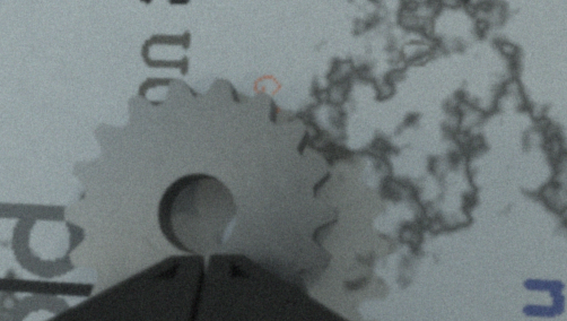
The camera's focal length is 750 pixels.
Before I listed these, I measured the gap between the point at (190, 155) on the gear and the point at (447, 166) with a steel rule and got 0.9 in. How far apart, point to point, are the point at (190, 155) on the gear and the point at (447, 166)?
It's 0.9 in, as stated.
